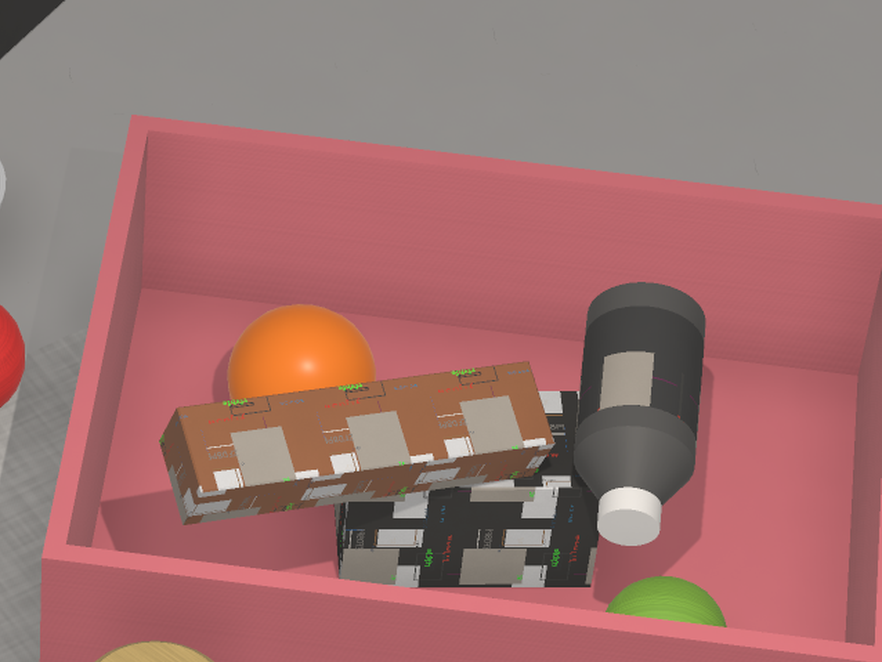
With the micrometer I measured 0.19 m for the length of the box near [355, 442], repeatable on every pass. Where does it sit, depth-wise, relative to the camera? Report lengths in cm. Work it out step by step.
True size ~ 19.0 cm (given)
Edge pixels: (166, 468), (545, 415)
Size in the image = sqrt((545 - 166)**2 + (468 - 415)**2) = 383 px
Focal length ~ 4480 px
Depth = focal length * true size / size in the image = 4480 * 19.0 / 383 = 222.2 cm
